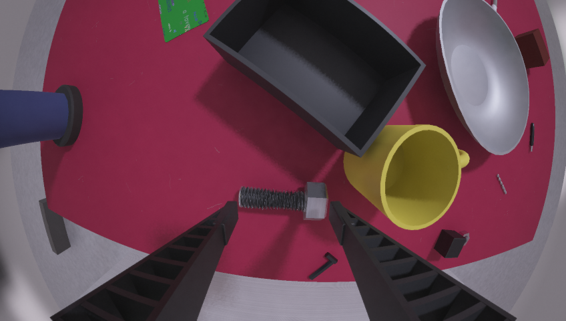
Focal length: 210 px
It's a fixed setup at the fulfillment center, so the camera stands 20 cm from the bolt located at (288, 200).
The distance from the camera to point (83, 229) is 143.1 cm.
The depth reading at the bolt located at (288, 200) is 20 cm.
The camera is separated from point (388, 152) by 12.4 cm.
